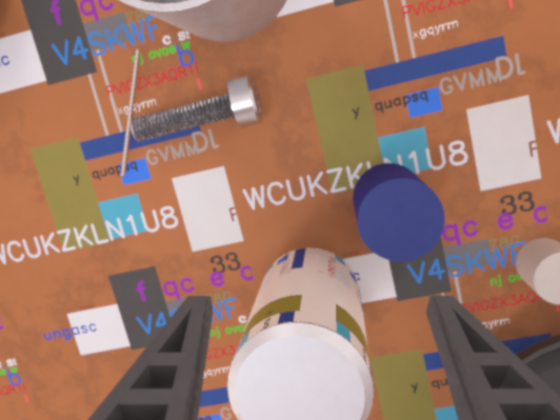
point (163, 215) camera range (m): 0.343
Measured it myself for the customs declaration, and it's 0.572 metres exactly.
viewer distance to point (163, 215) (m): 0.572
